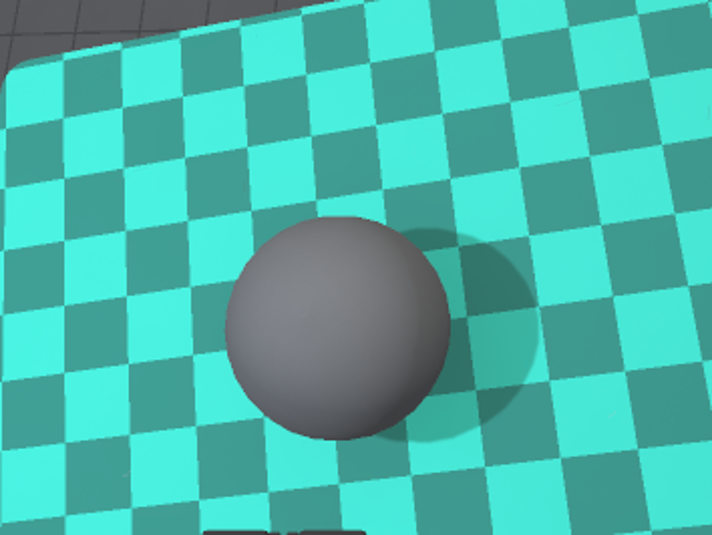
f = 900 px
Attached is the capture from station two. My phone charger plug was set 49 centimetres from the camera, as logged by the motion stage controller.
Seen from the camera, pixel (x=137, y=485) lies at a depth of 31.8 centimetres.
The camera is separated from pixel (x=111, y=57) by 35.3 centimetres.
